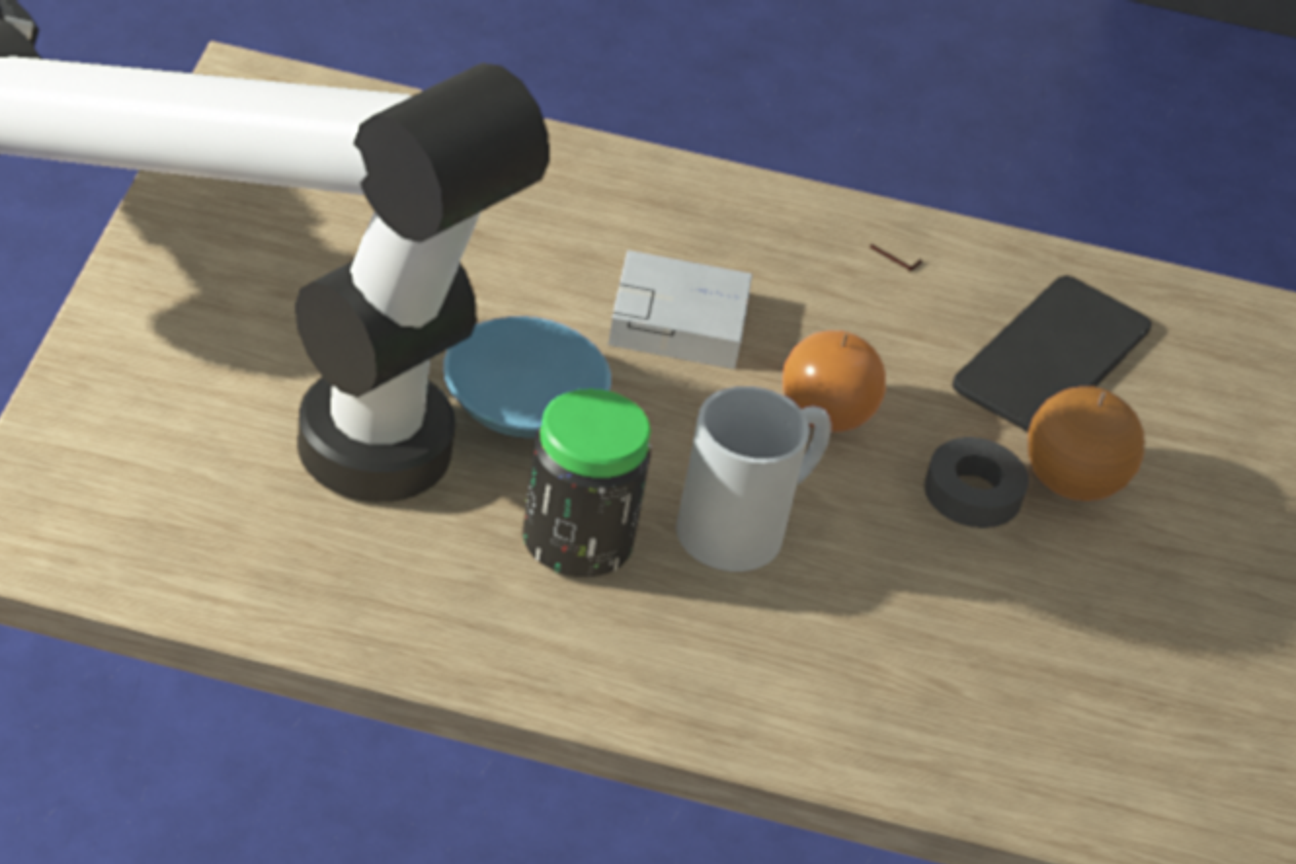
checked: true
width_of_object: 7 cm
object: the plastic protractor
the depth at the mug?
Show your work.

Physical span ~ 6.7 cm
Opposite edges: (690, 459), (792, 497)
Span in the image = sqrt((792 - 690)**2 + (497 - 459)**2) = 109 px
Focal length ~ 2750 px
Depth = focal length * physical span / span in the image = 2750 * 6.7 / 109 = 169.0 cm
